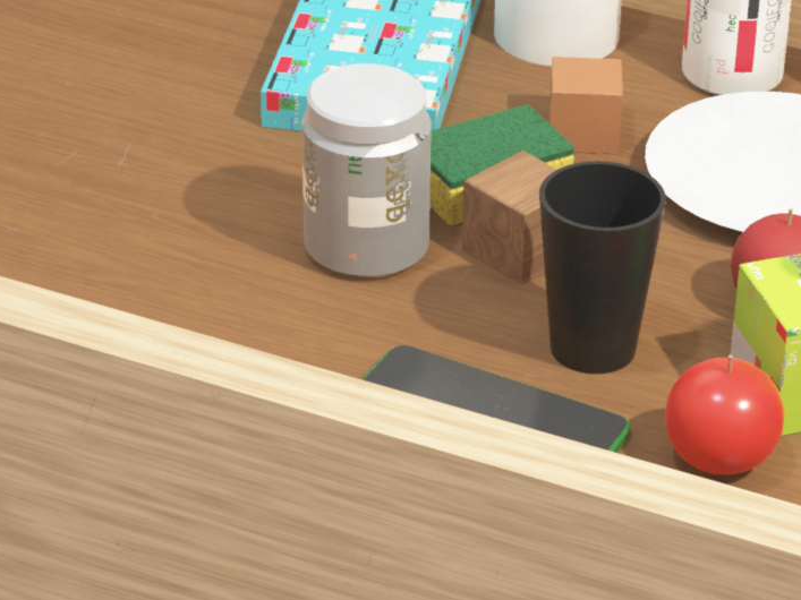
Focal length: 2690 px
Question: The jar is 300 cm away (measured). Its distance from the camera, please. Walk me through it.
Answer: Depth = 300.0 cm (as stated)
Answer: 300.0 cm
